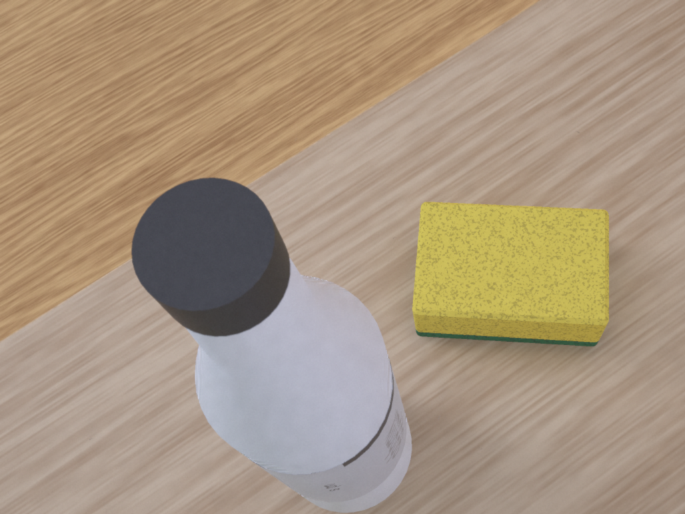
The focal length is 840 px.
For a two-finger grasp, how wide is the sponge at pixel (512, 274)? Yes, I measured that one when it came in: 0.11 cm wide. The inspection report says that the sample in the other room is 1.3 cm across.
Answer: That 0.11 cm doesn't fit this picture. I'd estimate 8.6 cm.
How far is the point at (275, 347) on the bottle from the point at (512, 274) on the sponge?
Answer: 19.4 cm.
